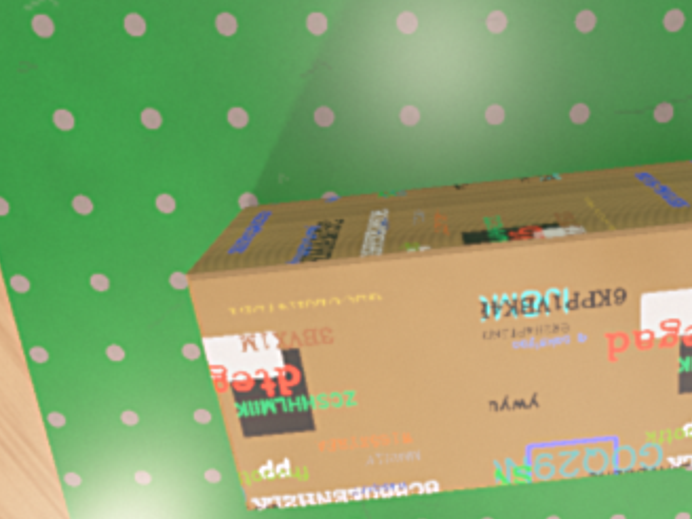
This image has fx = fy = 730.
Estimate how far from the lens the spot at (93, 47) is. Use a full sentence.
The range from the camera to the spot at (93, 47) is 6 inches.
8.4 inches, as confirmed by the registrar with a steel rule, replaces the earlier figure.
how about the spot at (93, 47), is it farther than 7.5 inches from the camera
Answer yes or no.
yes
